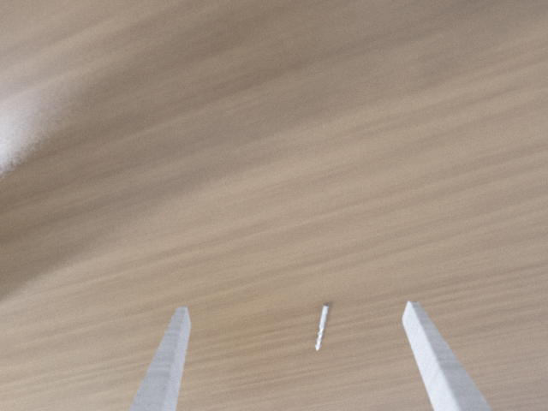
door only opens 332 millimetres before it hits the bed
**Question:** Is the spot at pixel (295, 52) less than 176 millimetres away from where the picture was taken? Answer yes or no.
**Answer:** yes

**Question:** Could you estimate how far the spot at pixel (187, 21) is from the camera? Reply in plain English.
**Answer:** The range from the camera to the spot at pixel (187, 21) is 140 millimetres.

